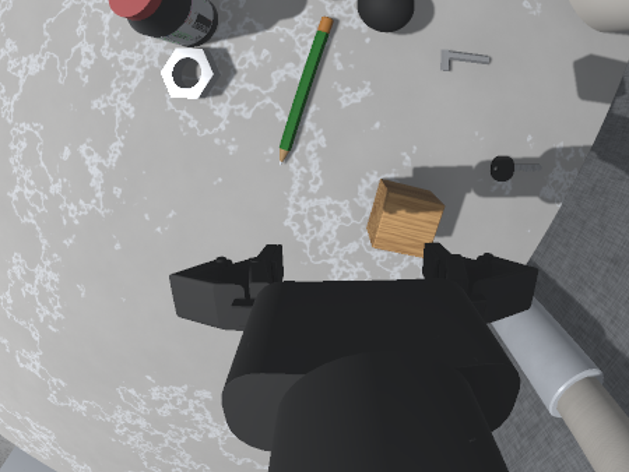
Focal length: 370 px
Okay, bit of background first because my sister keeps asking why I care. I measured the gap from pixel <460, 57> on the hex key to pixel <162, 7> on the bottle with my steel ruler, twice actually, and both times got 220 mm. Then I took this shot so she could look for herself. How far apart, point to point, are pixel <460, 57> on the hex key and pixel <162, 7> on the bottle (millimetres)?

220 mm.

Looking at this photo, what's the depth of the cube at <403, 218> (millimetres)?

266 mm.

